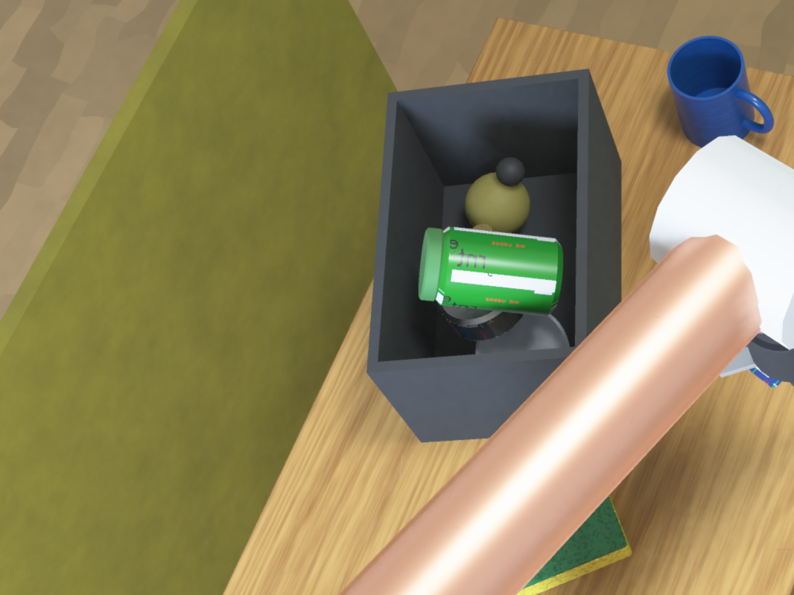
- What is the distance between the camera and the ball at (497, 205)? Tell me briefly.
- About 161 centimetres from the camera.
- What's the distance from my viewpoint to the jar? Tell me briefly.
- The jar sits about 145 centimetres away.
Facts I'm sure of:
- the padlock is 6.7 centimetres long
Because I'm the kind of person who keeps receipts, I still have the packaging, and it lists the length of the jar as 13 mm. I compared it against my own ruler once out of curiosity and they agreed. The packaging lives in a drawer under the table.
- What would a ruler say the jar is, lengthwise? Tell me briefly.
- It looks closer to 13 centimetres, so I'd double-check that 13 mm.
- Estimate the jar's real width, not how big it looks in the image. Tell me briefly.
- I'd put it at 7 centimetres.
